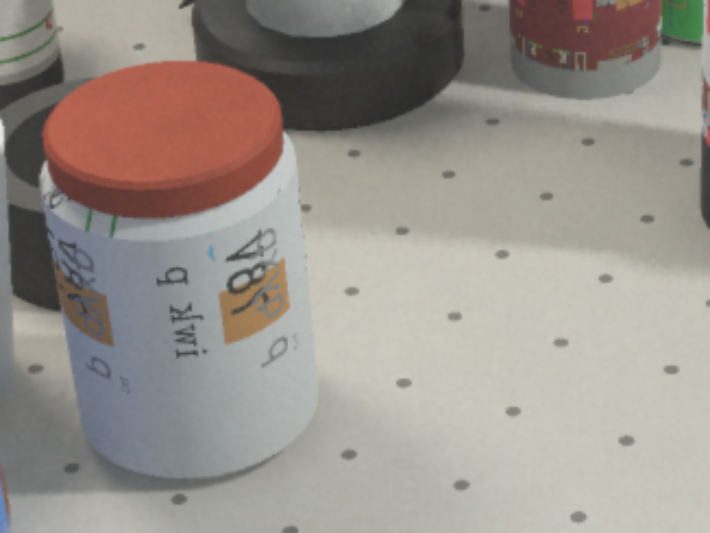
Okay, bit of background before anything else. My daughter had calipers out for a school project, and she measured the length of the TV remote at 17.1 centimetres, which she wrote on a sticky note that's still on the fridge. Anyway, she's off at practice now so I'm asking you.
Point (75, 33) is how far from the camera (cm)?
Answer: 115.1 centimetres.
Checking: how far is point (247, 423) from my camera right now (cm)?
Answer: 86.4 centimetres.
